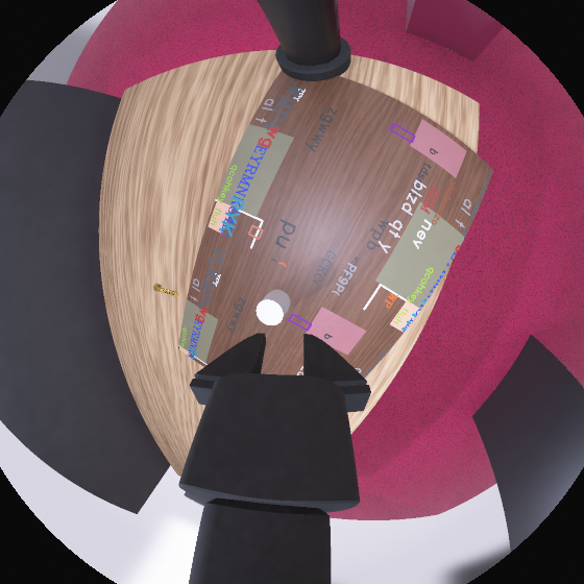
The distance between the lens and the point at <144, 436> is 67.3 centimeters.
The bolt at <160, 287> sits 29.8 centimeters from the camera.
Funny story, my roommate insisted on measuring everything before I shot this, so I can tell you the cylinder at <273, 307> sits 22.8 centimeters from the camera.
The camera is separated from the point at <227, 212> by 23.9 centimeters.
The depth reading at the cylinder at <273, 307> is 22.8 centimeters.
